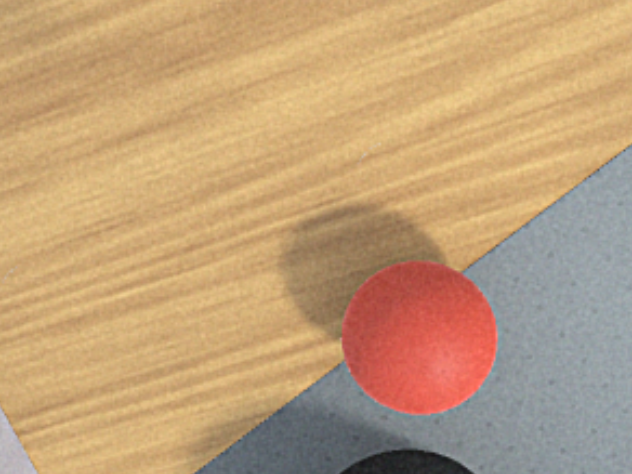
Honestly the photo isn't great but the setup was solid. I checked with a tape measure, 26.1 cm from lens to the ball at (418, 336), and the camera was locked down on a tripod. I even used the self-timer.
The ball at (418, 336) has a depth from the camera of 26.1 cm.
